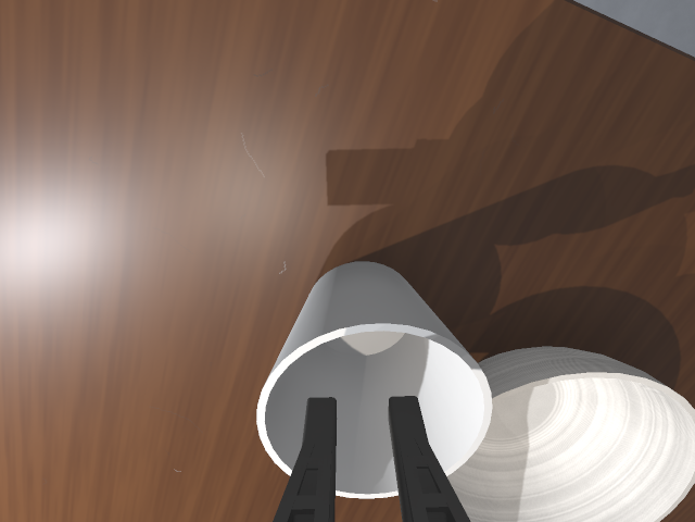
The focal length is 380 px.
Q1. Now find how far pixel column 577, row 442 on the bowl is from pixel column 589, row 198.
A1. Straight line: 16 centimetres.

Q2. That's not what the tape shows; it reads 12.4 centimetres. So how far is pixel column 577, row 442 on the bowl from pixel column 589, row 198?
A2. 12.4 centimetres

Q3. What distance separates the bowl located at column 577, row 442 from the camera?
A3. The camera is 19 centimetres from the bowl located at column 577, row 442.

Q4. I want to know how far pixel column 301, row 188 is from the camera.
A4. It's 14.3 centimetres away.

